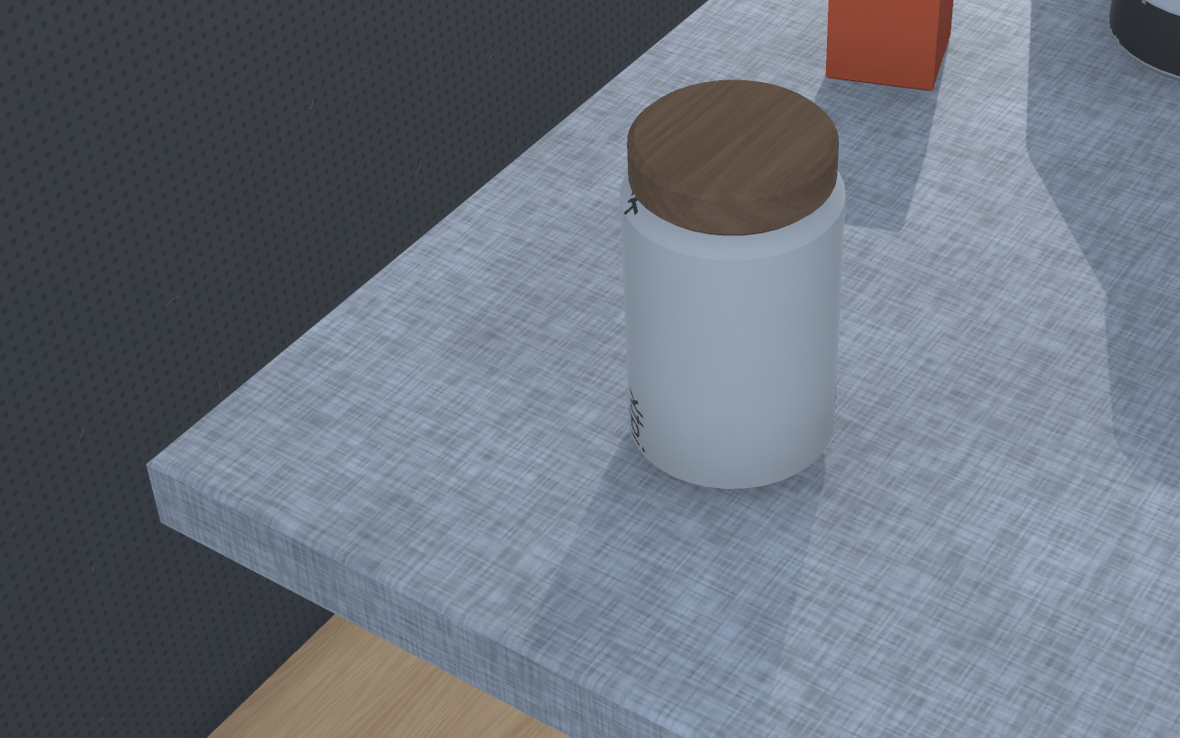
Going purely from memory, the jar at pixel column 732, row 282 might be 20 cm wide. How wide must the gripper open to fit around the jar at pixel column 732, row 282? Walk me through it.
Depth ~ 58.9 cm
Opposite edges: (623, 284), (841, 284)
Size in pixels = 841 - 623 = 218 px
Focal length ~ 2050 px
Actual size = depth * size in pixels / focal length = 58.9 * 218 / 2050 = 6.3 cm
